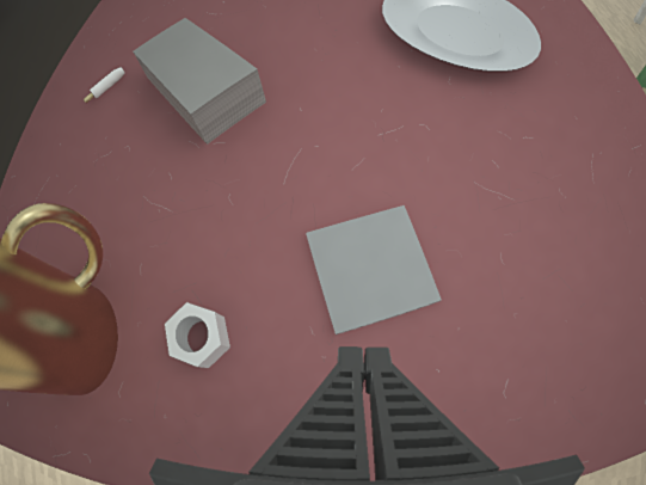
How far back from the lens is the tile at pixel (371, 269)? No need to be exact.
21 cm or so.
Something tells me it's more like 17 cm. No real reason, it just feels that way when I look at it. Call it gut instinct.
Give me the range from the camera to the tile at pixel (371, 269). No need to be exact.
Its depth is about 21 cm.
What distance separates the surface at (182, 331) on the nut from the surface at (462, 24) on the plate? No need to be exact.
About 35 cm.
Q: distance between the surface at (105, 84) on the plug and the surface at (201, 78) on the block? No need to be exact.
roughly 14 cm
